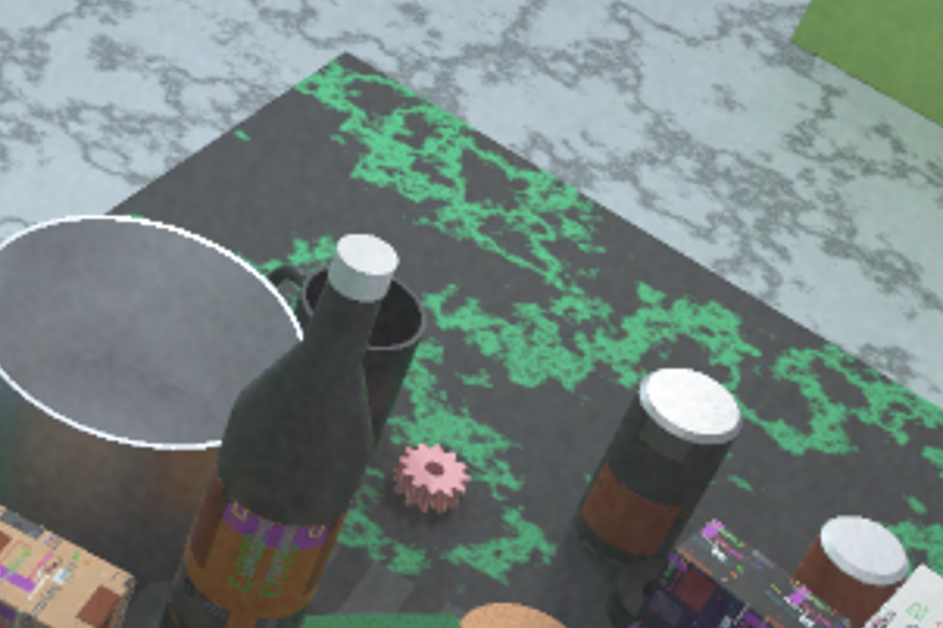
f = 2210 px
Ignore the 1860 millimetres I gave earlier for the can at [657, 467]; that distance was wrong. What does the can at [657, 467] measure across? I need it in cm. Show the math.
Distance from the camera ≈ 135.7 cm
Edges: (608, 444), (699, 492)
Apparent size = √((699 − 608)² + (492 − 444)²) = 103 px
Actual size = distance from the camera × apparent size ÷ focal length = 135.7 × 103 ÷ 2210 = 6.3 cm
